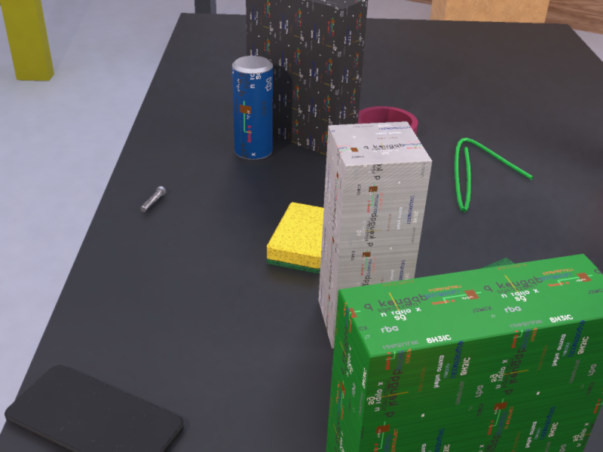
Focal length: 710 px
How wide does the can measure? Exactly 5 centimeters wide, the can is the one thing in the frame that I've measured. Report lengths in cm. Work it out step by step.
True size = 5.0 cm (given)
No estimate is needed, so the answer is 5.0 cm.
